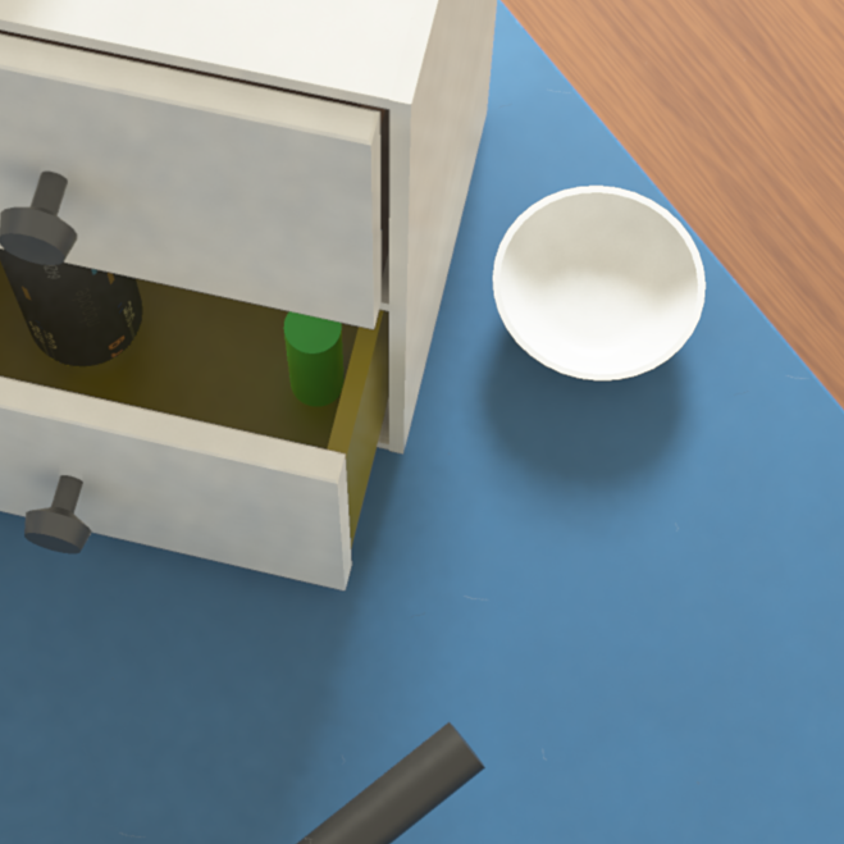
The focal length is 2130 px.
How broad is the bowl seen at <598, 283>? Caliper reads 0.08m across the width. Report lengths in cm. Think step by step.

Real span = 8.0 cm (as stated)
No estimate is needed, so the answer is 8.0 cm.
